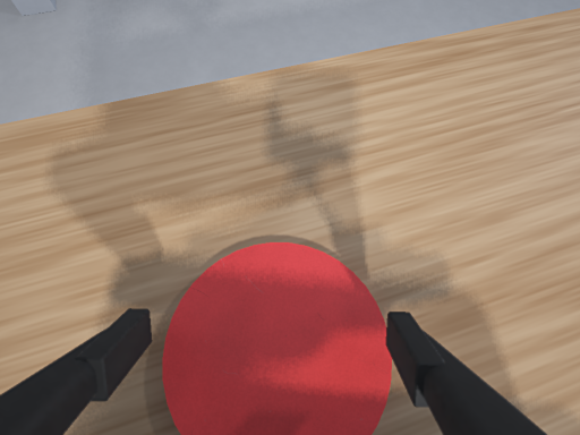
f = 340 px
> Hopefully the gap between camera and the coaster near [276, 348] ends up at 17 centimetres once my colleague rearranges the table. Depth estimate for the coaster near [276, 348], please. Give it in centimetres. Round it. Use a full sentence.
The z-distance from the camera to the coaster near [276, 348] is 14 centimetres.
